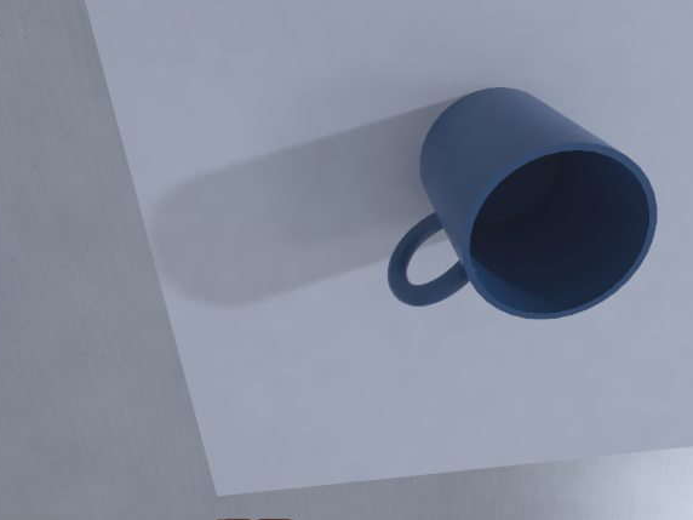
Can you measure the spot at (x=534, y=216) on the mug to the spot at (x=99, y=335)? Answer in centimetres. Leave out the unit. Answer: 26.1
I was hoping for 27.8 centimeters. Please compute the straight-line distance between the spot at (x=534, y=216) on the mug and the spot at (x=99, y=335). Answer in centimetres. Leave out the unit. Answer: 26.1
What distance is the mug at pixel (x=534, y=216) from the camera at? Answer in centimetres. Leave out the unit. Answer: 32.5
